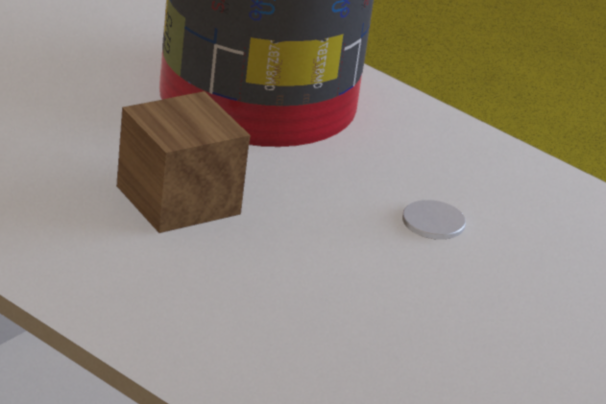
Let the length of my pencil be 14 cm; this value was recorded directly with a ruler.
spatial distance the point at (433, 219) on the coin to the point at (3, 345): 28.7 cm
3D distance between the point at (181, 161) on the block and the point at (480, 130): 12.5 cm
